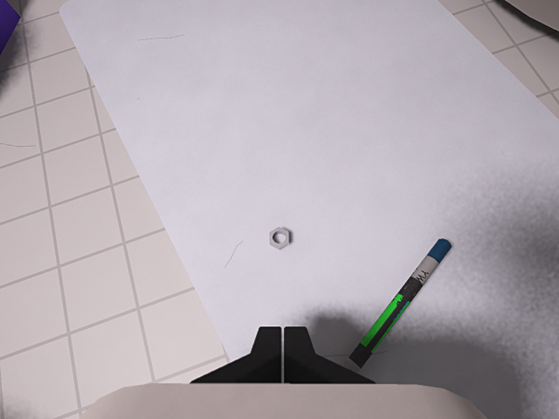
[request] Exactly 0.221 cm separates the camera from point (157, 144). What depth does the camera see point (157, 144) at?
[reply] It looks closer to 0.221m, so I'd double-check that 0.221 cm.
